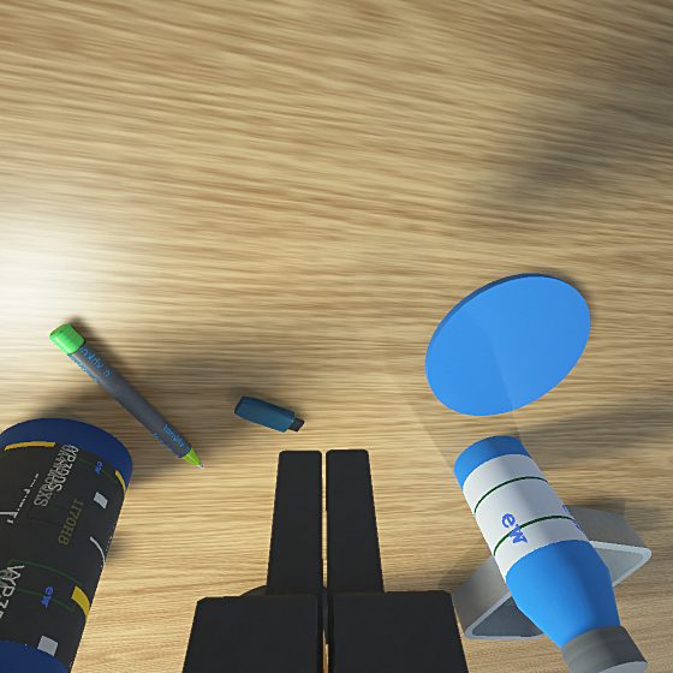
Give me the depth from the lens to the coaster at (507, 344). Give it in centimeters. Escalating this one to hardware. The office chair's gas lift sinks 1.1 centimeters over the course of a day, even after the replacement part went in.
21
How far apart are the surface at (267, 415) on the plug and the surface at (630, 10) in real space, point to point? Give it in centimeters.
21.3
